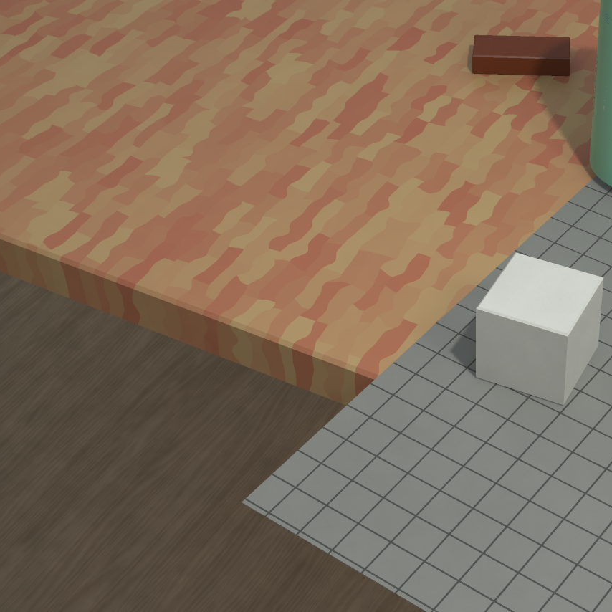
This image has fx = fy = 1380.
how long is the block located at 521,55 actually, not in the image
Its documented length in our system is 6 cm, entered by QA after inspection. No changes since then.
6 cm
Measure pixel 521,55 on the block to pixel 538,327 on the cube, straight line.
roughly 28.9 cm
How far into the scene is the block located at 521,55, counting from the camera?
roughly 85.7 cm
